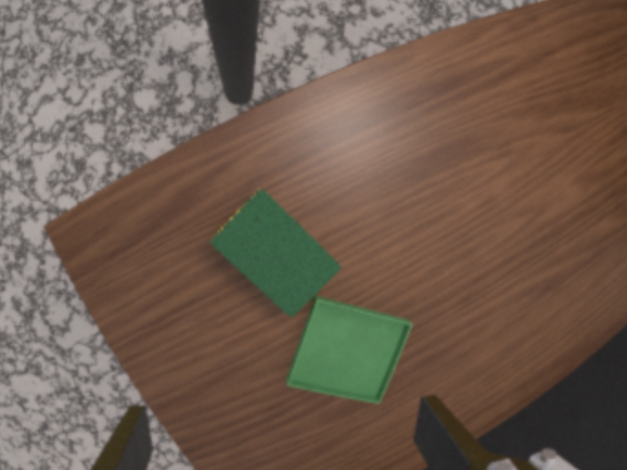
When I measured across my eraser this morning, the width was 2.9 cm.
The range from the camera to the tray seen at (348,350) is 44.2 cm.
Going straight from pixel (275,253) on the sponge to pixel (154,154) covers 92.2 cm.
